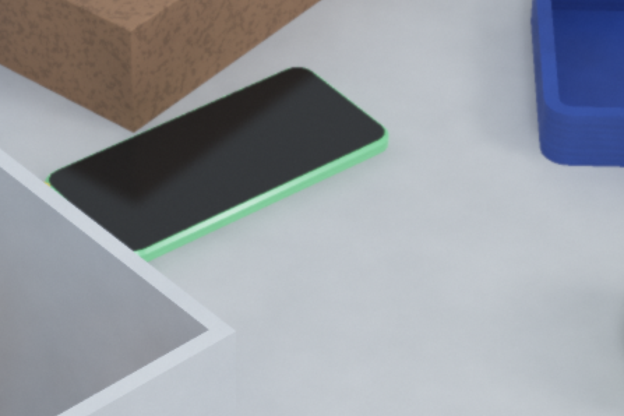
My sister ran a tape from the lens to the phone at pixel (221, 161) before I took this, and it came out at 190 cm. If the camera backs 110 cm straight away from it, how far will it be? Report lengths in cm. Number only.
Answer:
300
